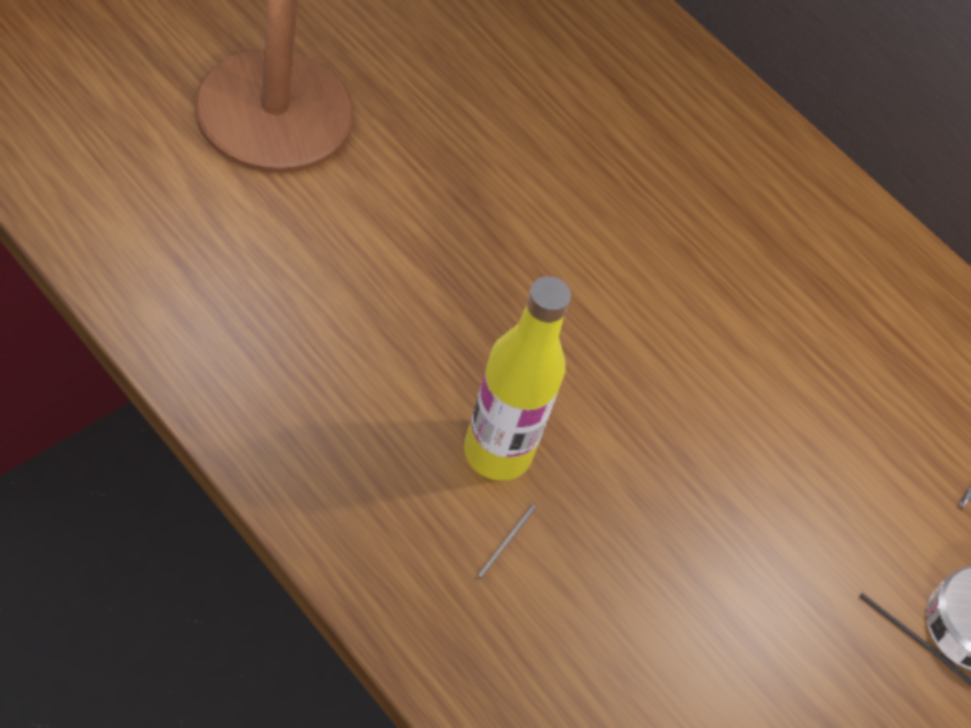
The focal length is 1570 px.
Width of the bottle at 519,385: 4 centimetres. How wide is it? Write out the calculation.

Real size ≈ 4.0 cm (given)
Answer: 4.0 cm
